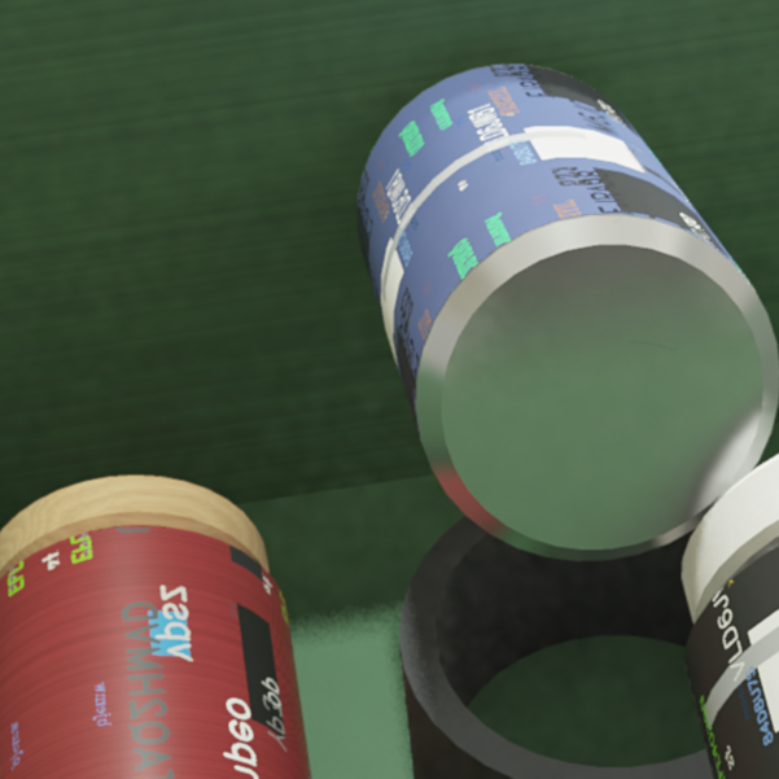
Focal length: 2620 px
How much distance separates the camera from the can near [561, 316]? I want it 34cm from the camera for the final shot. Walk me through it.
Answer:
True size ≈ 6.5 cm
Opposite edges: (413, 419), (693, 209)
Size in pixels = √((693 − 413)² + (419 − 209)²) = 350 px
Depth = focal length × true size ÷ size in pixels = 2620 × 6.5 ÷ 350 = 48.7 cm
